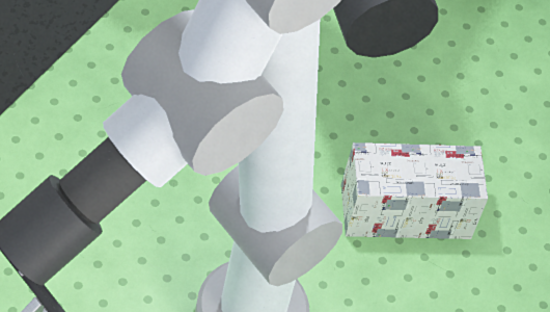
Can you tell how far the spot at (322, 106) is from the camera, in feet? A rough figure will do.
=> about 7 ft
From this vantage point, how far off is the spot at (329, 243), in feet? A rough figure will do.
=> about 6 ft
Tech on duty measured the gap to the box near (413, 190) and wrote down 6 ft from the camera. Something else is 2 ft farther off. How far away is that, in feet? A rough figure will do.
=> 8 ft
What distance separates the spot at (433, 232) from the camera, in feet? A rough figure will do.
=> about 6 ft
